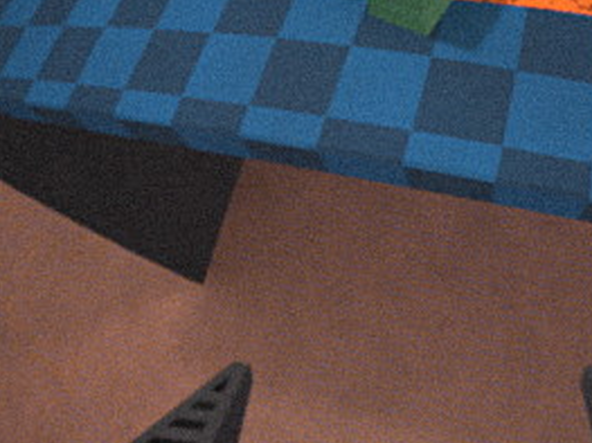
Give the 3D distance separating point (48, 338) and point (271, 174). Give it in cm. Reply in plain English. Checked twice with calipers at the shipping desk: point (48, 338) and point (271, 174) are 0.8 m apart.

The segment joining point (48, 338) and point (271, 174) has a length of 80 centimetres.

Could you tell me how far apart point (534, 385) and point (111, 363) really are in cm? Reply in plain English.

The straight-line distance between point (534, 385) and point (111, 363) is 104.7 centimetres.

